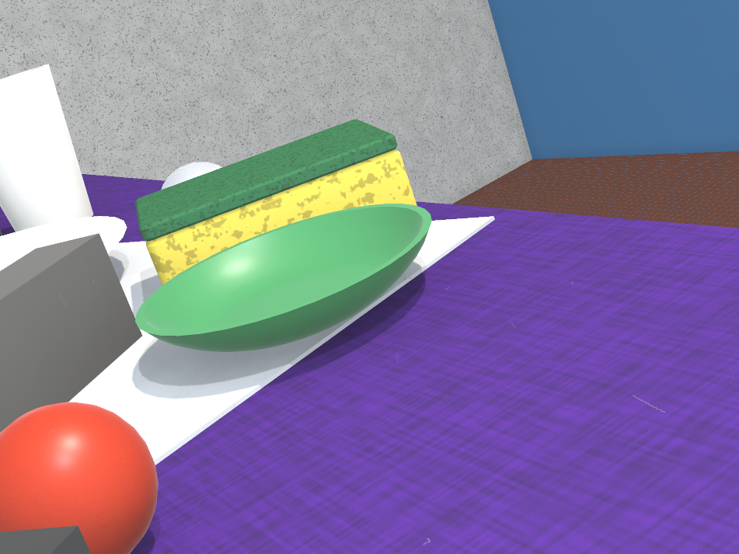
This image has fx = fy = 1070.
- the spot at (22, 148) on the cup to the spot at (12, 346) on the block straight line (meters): 0.337
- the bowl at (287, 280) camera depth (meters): 0.395
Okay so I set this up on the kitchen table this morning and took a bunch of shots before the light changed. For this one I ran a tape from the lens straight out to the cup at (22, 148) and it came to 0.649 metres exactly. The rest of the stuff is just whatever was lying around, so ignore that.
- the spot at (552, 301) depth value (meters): 0.31
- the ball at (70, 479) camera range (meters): 0.226
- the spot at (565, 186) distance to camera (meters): 3.815
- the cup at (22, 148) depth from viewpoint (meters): 0.649
